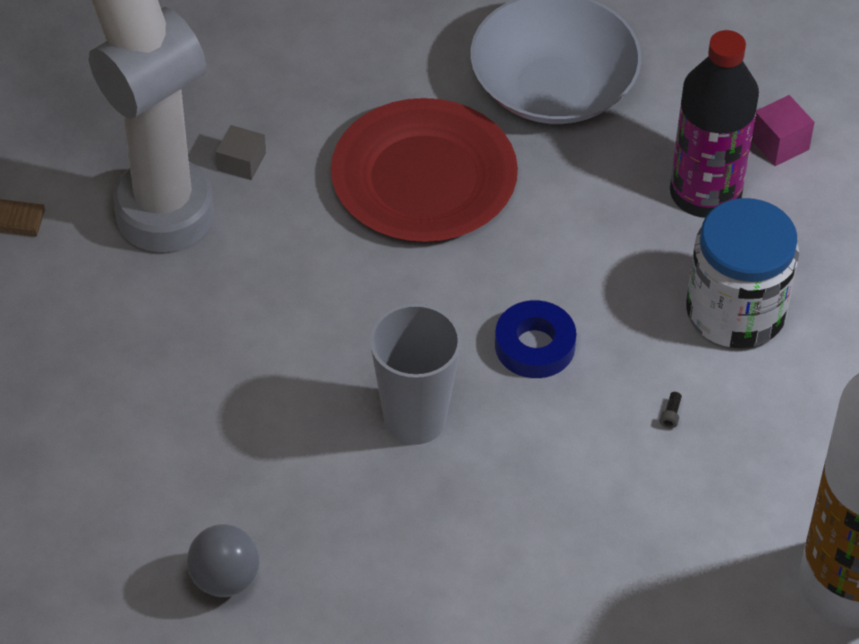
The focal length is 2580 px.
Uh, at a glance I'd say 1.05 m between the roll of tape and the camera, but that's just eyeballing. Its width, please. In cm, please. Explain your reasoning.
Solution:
Distance from the camera ≈ 215.9 cm
Edge pixels: (495, 339), (575, 339)
Apparent size = 575 - 495 = 80 px
Actual size = distance from the camera * apparent size / focal length = 215.9 * 80 / 2580 = 6.7 cm
